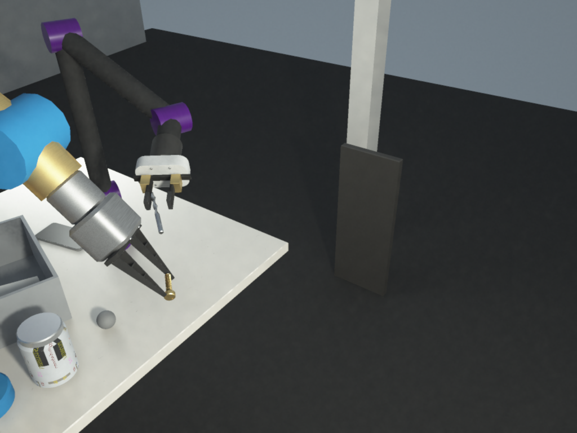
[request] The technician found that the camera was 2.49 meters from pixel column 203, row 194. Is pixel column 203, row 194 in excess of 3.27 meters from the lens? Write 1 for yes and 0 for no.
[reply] 0
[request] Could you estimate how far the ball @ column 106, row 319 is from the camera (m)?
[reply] 0.84 meters
